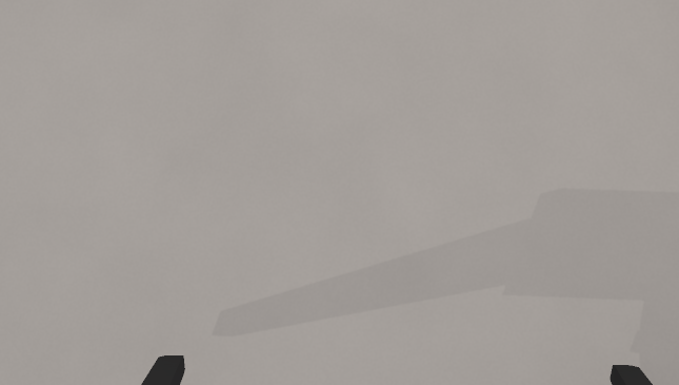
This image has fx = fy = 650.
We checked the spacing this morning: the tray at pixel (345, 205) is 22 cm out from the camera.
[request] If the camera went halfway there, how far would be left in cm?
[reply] 11cm
